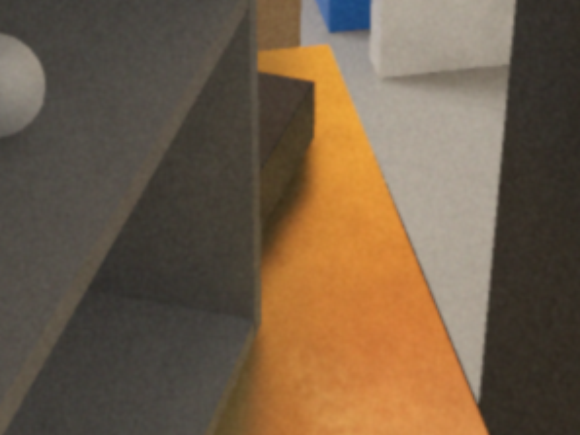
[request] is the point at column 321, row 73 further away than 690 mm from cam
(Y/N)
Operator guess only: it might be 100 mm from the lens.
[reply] Y
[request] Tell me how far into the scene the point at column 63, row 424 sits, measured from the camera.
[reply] approximately 766 mm
